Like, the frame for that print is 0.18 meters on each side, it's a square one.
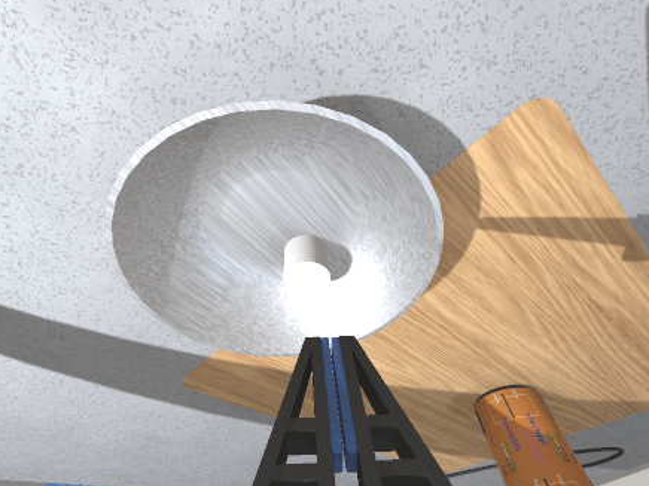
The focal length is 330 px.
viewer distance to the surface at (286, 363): 0.299 meters
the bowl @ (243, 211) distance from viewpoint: 0.187 meters
